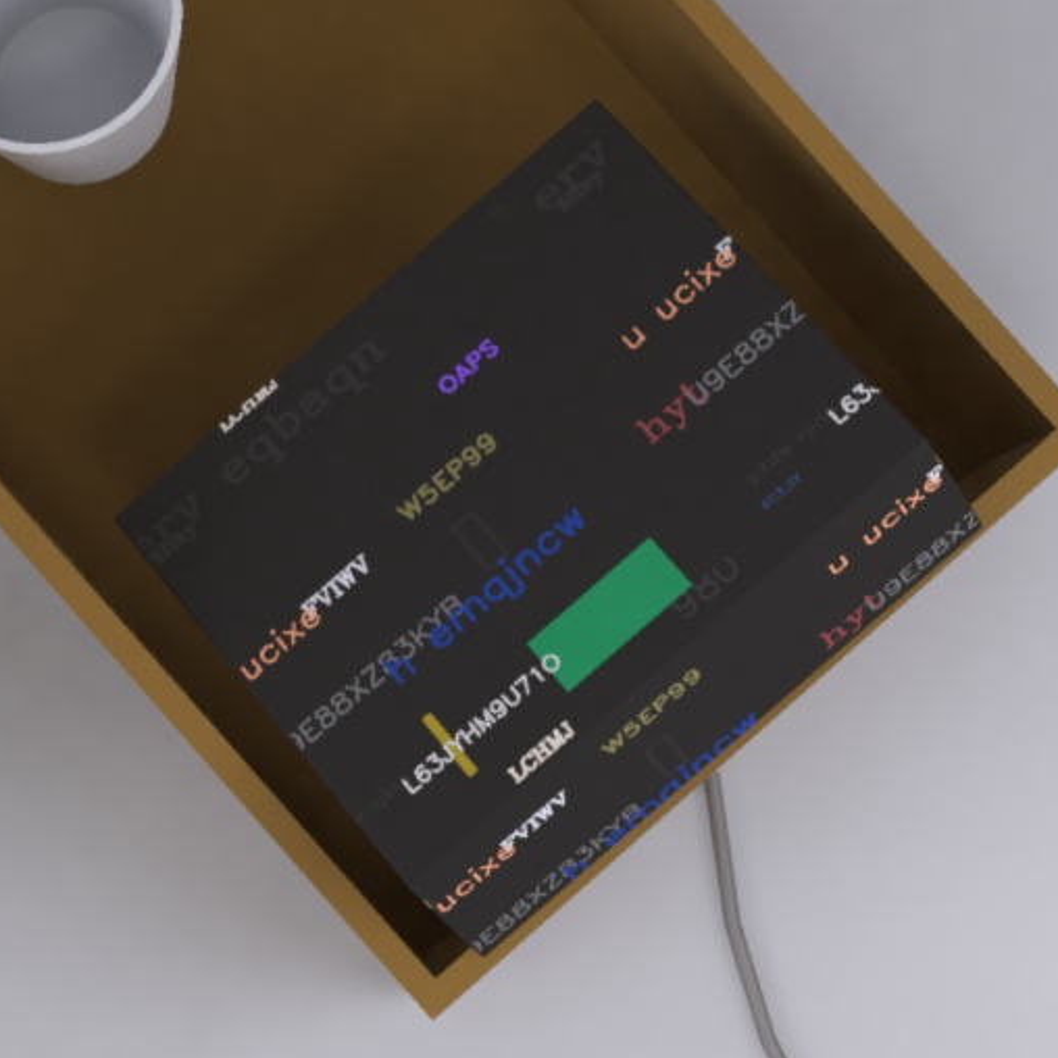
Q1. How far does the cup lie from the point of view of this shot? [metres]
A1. 1.6

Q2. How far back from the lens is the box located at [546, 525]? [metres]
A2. 1.44

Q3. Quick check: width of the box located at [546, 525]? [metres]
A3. 0.19

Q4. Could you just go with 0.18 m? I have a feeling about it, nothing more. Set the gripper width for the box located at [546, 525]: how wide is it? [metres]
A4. 0.19

